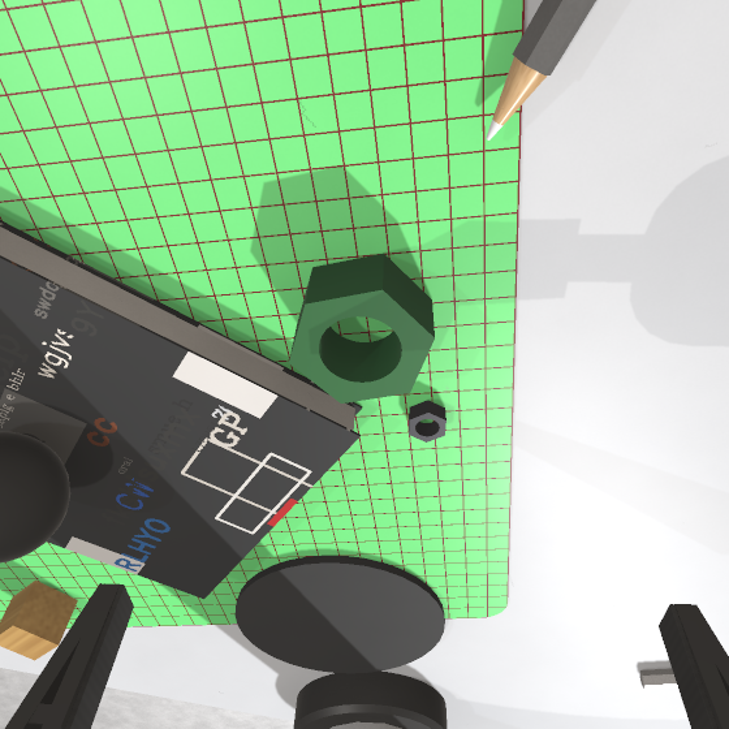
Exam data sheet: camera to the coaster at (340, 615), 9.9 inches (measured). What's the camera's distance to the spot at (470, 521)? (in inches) 8.5 inches
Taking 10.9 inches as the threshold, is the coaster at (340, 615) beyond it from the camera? no
